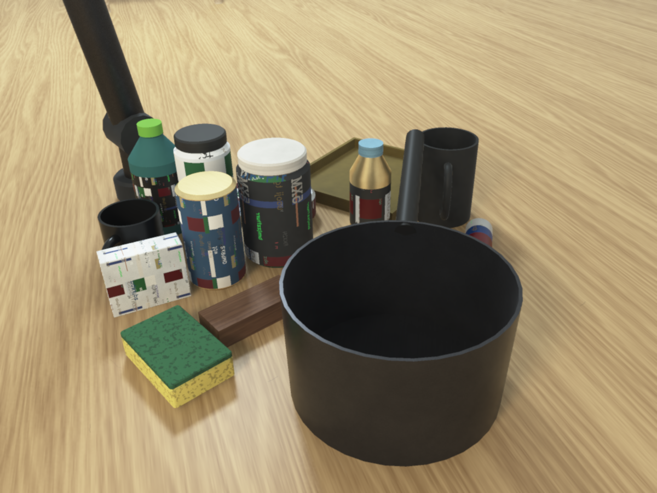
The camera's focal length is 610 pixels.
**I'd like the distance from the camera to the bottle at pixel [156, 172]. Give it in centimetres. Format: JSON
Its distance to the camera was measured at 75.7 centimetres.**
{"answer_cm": 75.7}

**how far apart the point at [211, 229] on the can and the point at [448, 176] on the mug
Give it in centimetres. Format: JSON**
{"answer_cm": 28.9}

